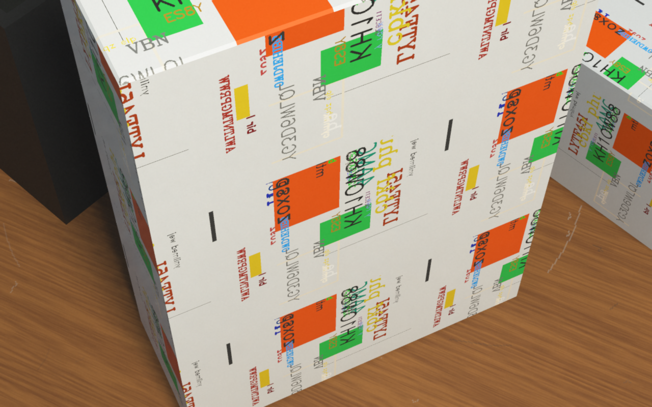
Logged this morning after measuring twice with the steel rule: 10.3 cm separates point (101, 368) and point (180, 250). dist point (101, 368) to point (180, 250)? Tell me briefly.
It's 10.3 cm.

